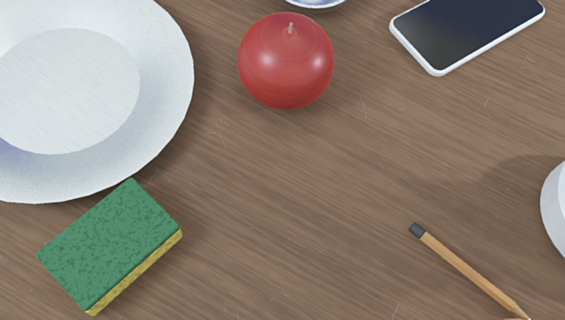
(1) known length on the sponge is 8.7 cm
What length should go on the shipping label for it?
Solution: 8.7 cm
